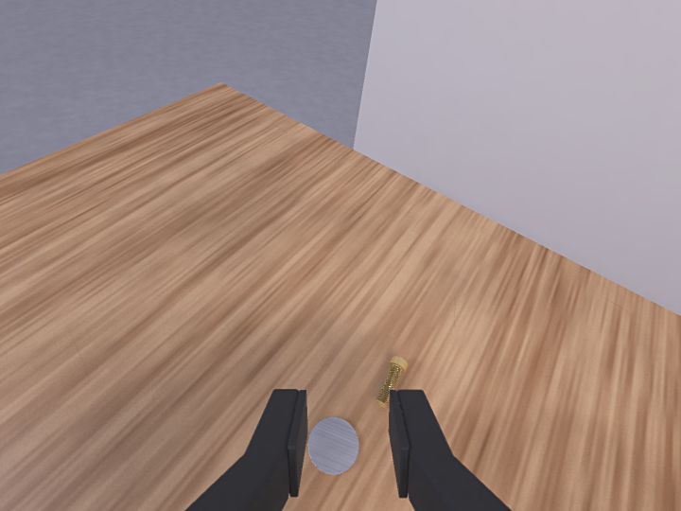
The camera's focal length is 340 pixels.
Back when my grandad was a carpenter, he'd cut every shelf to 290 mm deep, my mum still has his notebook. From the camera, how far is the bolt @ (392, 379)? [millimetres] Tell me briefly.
The camera is 180 mm from the bolt @ (392, 379).

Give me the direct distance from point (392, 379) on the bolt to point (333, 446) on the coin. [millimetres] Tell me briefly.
Approximately 44 mm.

